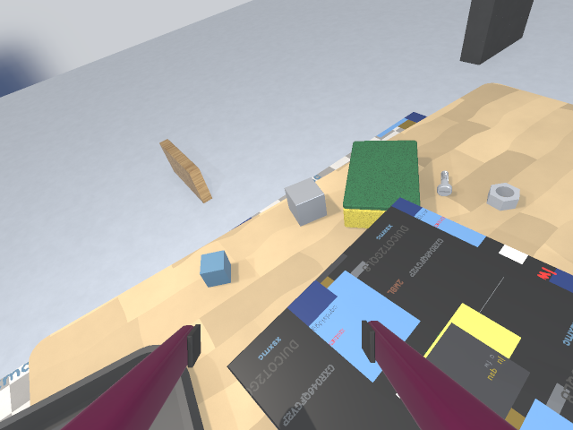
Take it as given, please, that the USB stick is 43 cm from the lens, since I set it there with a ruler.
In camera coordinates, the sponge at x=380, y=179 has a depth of 35 cm.
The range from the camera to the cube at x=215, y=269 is 31.8 cm.
